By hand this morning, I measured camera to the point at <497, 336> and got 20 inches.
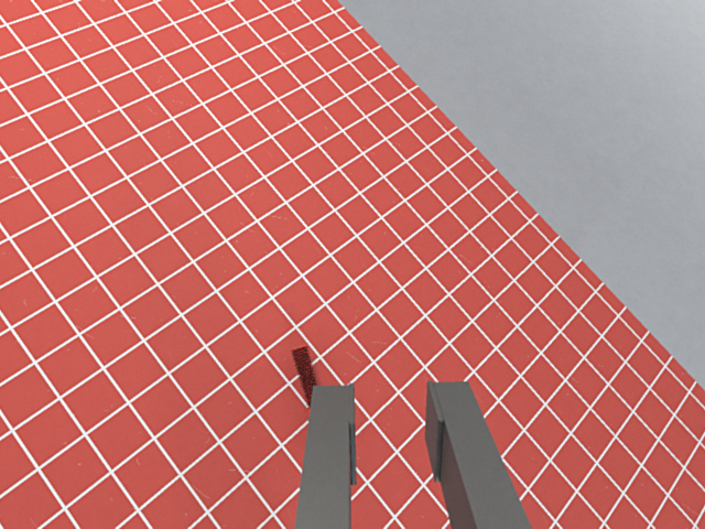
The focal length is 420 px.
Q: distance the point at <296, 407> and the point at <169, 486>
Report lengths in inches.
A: It comes to 5.3 inches.
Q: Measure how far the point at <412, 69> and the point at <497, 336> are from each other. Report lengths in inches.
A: It comes to 76.9 inches.
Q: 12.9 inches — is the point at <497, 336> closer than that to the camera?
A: Nope.
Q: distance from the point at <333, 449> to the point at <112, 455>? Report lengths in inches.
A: I get 14.6 inches.
